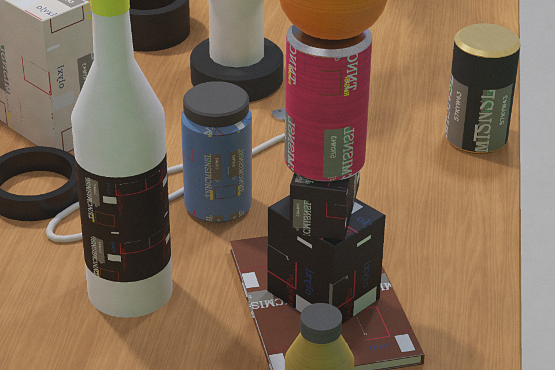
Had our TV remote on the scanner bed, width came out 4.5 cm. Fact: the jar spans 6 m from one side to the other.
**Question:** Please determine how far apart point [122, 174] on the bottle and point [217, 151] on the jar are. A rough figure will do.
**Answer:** approx 16 cm

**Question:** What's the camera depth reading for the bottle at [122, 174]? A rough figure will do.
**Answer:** Close to 106 cm.

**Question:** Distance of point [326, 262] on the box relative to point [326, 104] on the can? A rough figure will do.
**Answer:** Roughly 15 cm in a straight line.

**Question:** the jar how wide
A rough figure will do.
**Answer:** That 6 m doesn't fit this picture. I'd estimate 6 cm.

